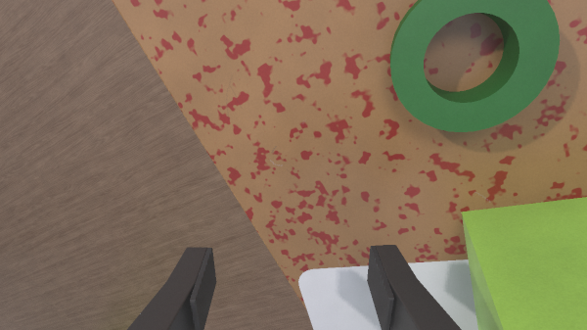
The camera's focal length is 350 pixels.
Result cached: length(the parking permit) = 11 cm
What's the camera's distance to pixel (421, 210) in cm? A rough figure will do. 18 cm.
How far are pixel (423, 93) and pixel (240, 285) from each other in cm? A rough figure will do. 155 cm.
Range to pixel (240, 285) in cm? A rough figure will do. 156 cm.
